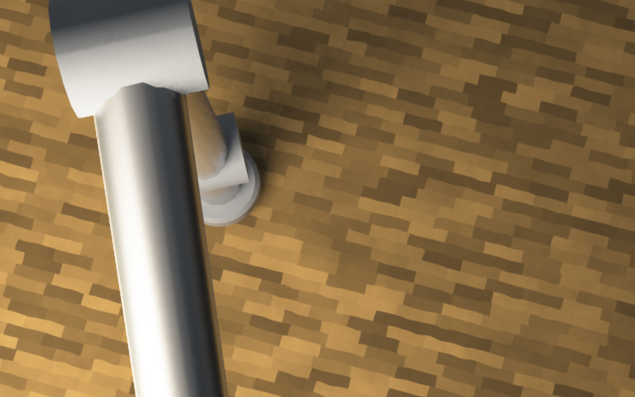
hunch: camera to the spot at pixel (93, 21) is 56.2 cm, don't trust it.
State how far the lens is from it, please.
The spot at pixel (93, 21) is at a depth of 58.5 cm.

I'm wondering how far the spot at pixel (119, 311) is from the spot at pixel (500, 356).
The 3D distance between the spot at pixel (500, 356) and the spot at pixel (119, 311) comes to 36.7 cm.

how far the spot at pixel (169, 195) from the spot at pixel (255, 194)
From the spot at pixel (169, 195) to the spot at pixel (255, 194) it is 56.8 cm.

